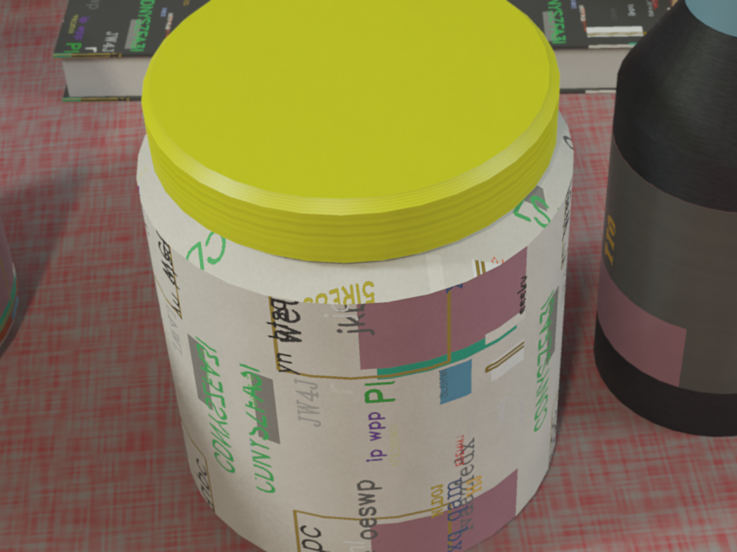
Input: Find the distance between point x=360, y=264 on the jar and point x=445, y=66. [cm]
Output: 4.4
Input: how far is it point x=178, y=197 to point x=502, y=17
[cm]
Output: 7.3
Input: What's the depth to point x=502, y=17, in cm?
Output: 30.4
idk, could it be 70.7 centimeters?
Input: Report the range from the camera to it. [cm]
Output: 30.4
